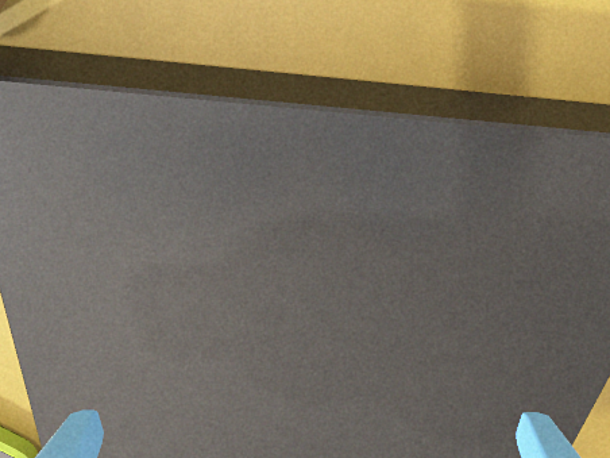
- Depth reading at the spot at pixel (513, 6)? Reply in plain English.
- I'd estimate 12.9 cm.
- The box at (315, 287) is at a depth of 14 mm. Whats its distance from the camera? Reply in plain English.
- Roughly 14.5 cm. The 14 mm figure must have the wrong number or unit.
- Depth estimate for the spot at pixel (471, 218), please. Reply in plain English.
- Roughly 13.4 cm from the viewpoint.
